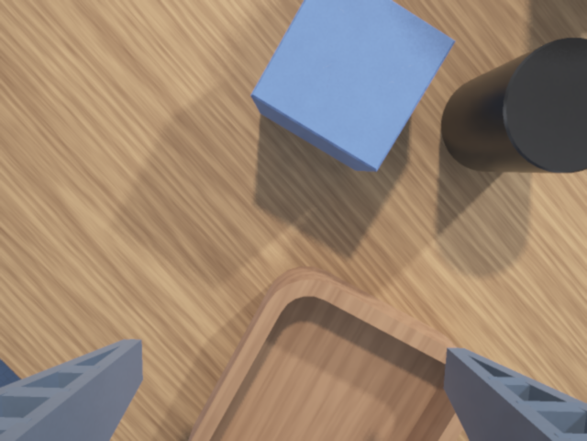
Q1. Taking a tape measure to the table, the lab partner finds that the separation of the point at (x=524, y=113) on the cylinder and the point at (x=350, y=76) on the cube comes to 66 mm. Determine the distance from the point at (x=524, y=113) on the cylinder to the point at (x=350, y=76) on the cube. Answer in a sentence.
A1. It comes to 66 mm.

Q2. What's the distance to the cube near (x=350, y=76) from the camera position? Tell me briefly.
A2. Depth: 169 mm.

